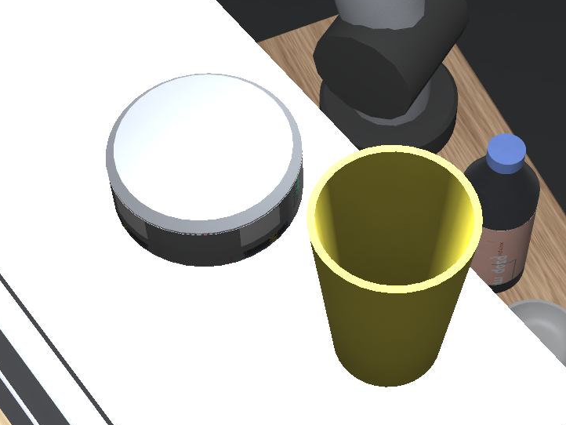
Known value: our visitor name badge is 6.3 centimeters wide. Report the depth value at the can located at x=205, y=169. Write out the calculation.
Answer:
Real size ≈ 8.3 cm
Edges: (108, 176), (303, 163)
Size in the image = √((303 − 108)² + (176 − 163)²) = 195 px
Focal length ≈ 1500 px
Distance from the camera = focal length × real size / size in the image = 1500 × 8.3 / 195 = 63.8 cm
